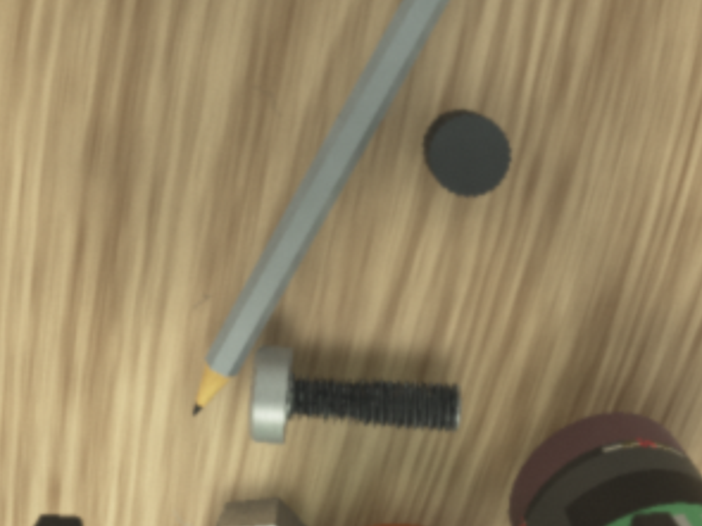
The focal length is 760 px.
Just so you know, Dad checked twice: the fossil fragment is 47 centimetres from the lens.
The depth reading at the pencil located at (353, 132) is 16 centimetres.
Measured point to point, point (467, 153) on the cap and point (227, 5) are 6 centimetres apart.
